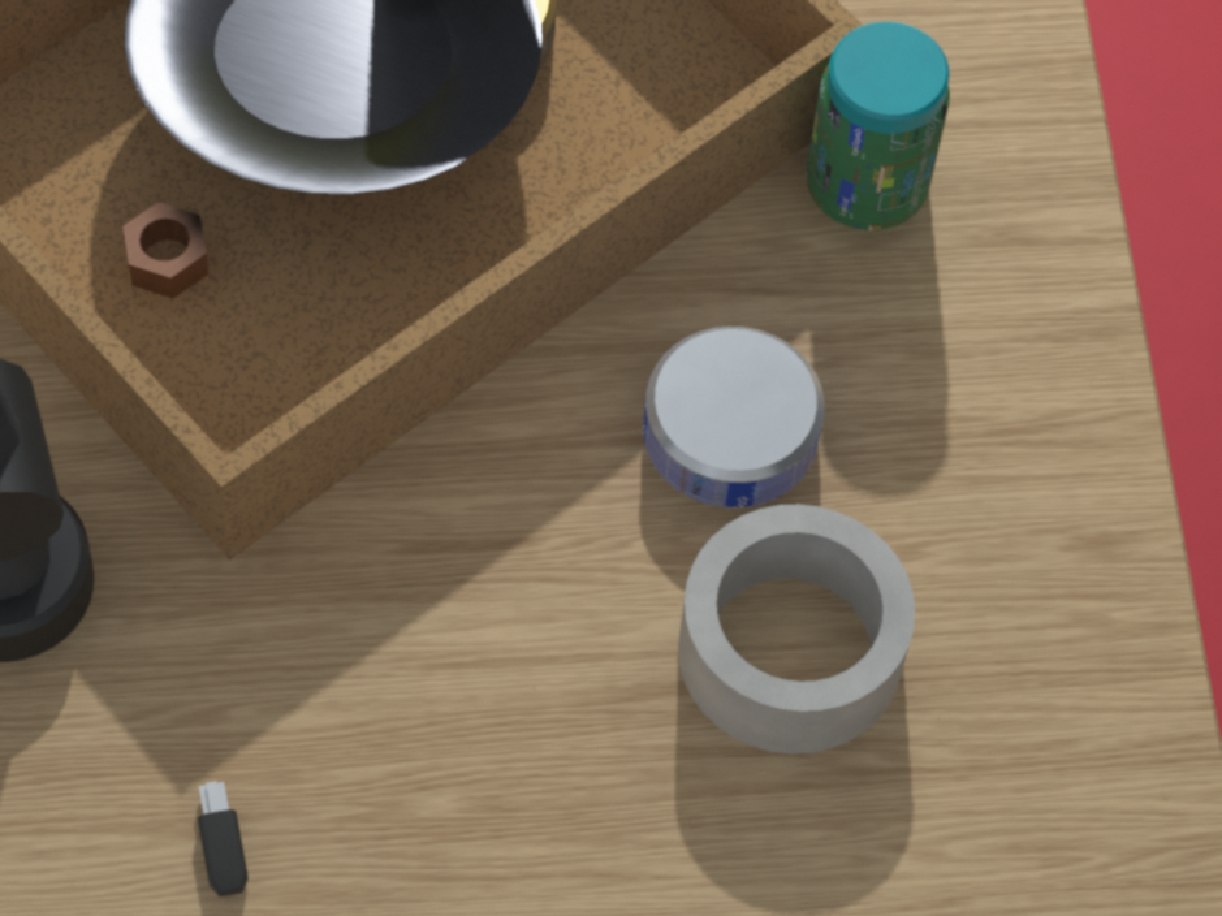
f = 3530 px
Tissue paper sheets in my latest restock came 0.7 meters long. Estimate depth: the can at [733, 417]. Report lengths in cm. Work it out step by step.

Real size ~ 8.4 cm
Endpoints: (646, 399), (819, 434)
Size in pixels = sqrt((819 - 646)**2 + (434 - 399)**2) = 177 px
Distance = focal length * real size / size in pixels = 3530 * 8.4 / 177 = 167.5 cm
